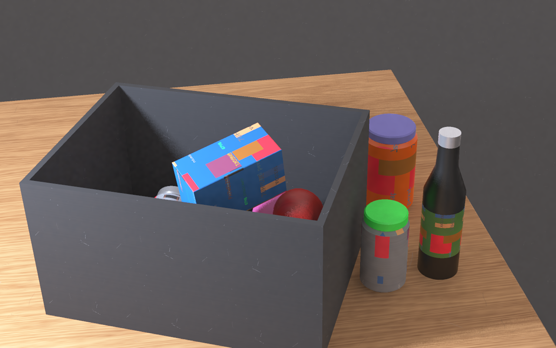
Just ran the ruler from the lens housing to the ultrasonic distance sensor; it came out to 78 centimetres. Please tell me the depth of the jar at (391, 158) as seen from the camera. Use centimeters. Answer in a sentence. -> In camera coordinates, the jar at (391, 158) has a depth of 139.8 centimetres.
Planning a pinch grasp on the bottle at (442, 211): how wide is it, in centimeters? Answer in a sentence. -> The bottle at (442, 211) has a width of 5.8 centimetres.
